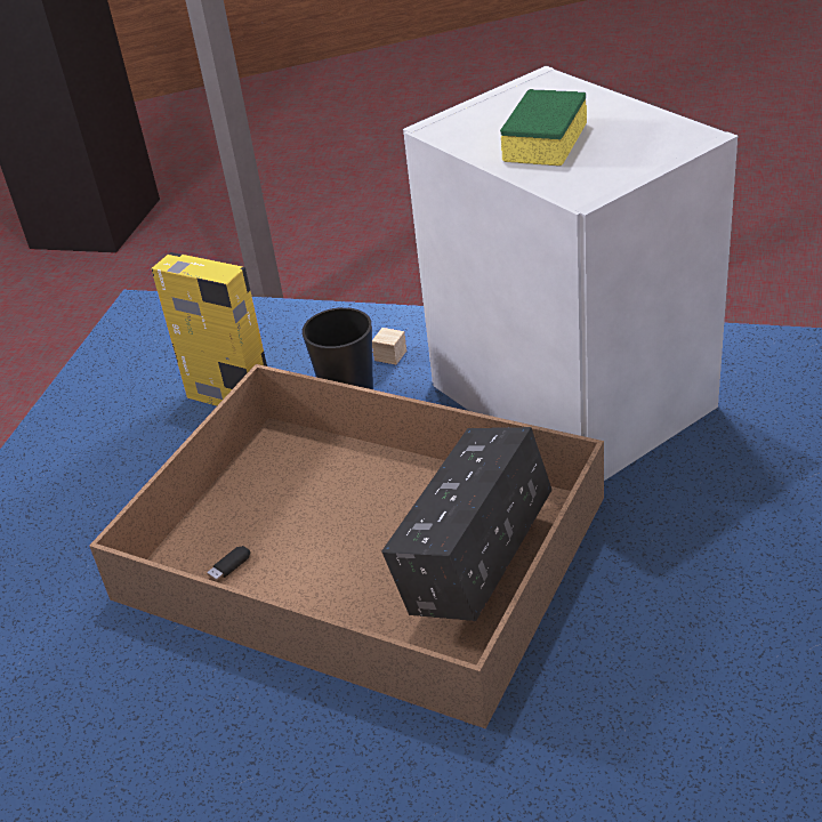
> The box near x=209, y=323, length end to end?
approximately 16 centimetres
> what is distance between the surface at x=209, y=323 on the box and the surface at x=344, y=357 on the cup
approximately 16 centimetres
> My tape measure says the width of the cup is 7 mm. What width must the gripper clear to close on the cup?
7 mm can't be right. It looks like about 7 centimetres.
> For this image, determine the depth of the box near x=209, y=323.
approximately 130 centimetres
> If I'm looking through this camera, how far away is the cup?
approximately 127 centimetres
